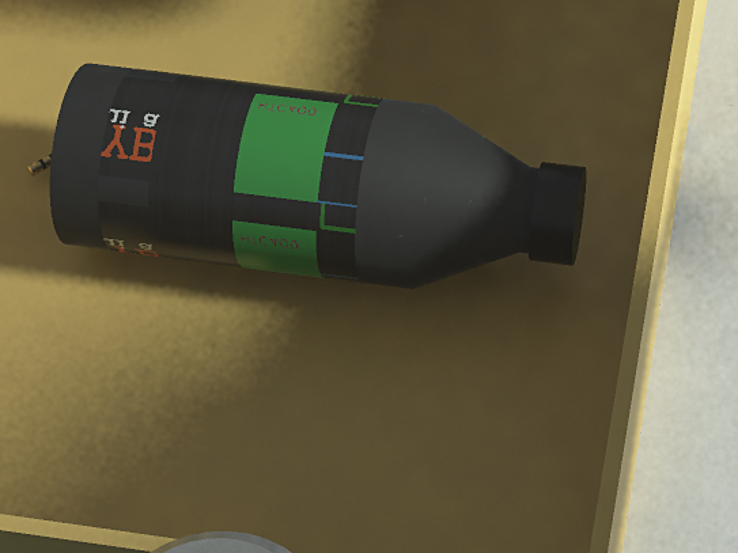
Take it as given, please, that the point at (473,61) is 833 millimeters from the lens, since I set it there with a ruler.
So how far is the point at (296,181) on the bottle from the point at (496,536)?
124 millimeters
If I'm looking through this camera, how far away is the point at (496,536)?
726 millimeters
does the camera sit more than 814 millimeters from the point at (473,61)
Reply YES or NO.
YES
